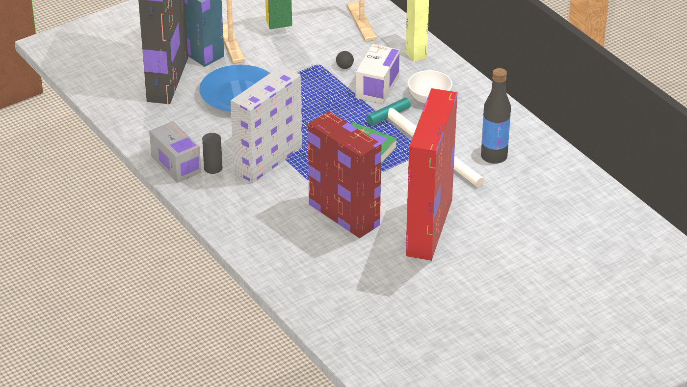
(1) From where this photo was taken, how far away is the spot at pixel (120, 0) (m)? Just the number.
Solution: 6.22
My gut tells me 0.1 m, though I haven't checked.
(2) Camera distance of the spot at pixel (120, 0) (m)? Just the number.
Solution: 6.22
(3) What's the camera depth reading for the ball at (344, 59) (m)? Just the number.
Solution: 4.48
